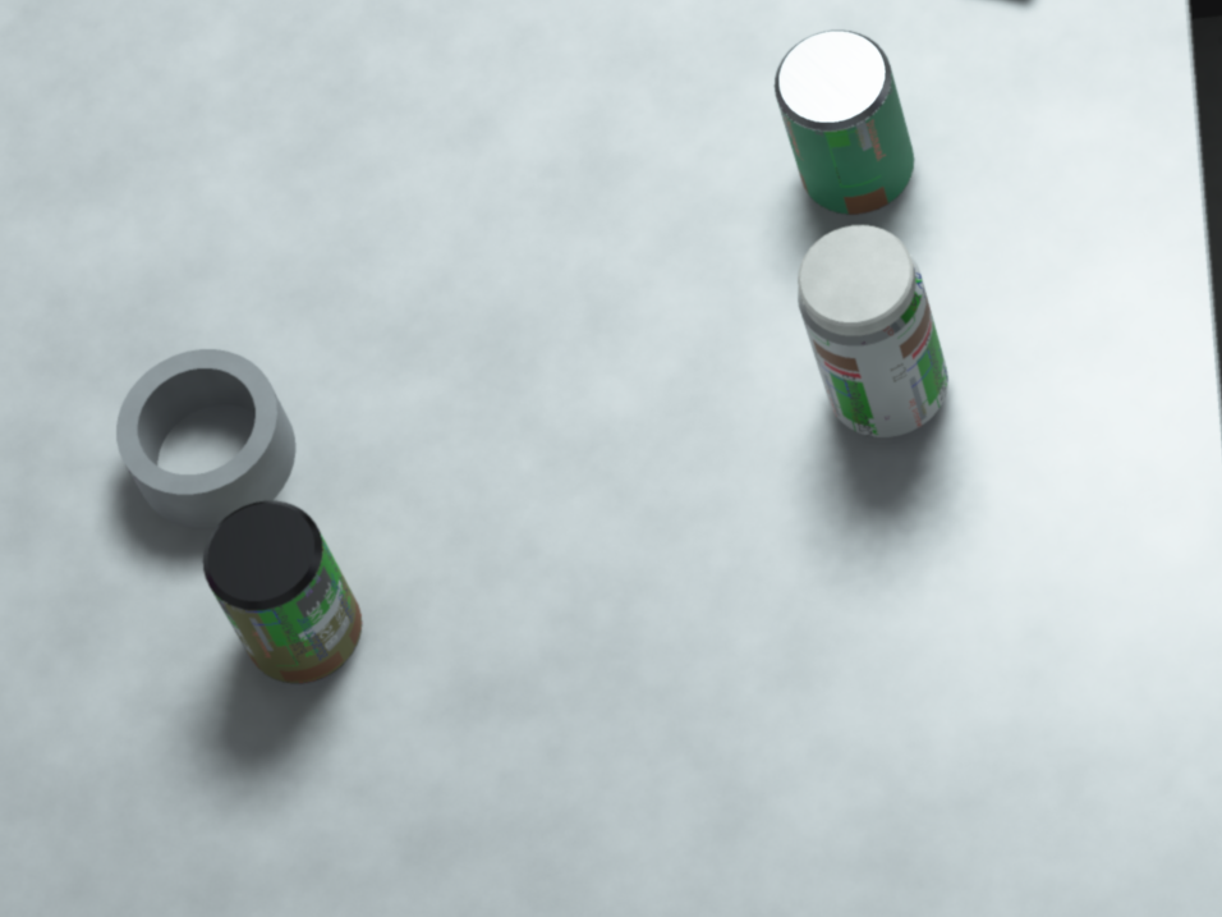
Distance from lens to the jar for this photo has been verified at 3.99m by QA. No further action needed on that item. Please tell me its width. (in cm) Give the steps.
Distance = 399.0 cm (as stated)
Opposite edges: (812, 348), (931, 314)
Span in the image = sqrt((931 - 812)^2 + (348 - 314)^2) = 124 px
Focal length: about 5090 px
Physical span = distance * span in the image / focal length = 399.0 * 124 / 5090 = 9.7 cm
